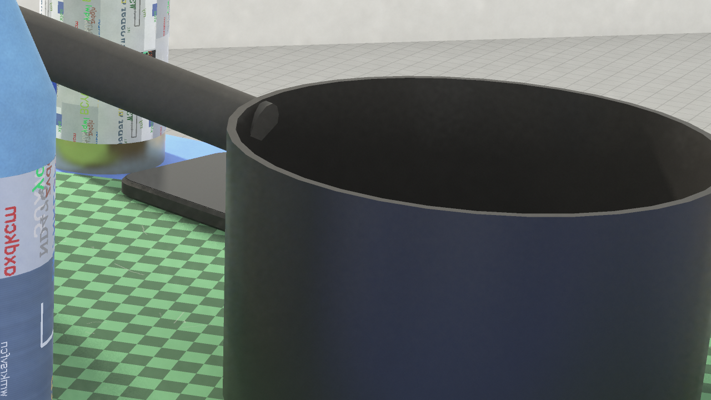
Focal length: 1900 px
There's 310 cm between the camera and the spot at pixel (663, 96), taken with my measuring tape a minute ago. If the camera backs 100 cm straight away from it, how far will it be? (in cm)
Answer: 410
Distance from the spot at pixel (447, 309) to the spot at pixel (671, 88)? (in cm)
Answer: 277.4
